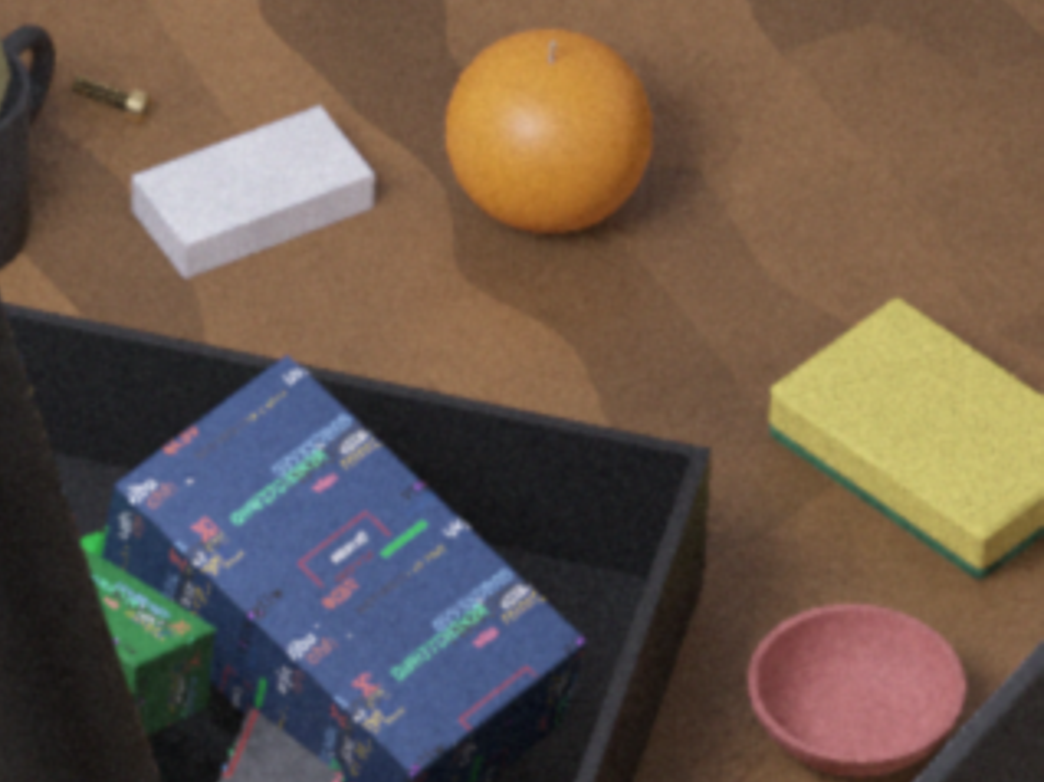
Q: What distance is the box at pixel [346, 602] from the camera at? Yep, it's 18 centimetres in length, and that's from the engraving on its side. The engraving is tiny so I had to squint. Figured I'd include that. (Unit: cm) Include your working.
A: Actual size ~ 18.0 cm (given)
Endpoints: (176, 442), (507, 766)
Size in pixels = sqrt((507 - 176)**2 + (766 - 442)**2) = 463 px
Focal length ~ 12720 px
Depth = focal length * actual size / size in pixels = 12720 * 18.0 / 463 = 494.5 cm
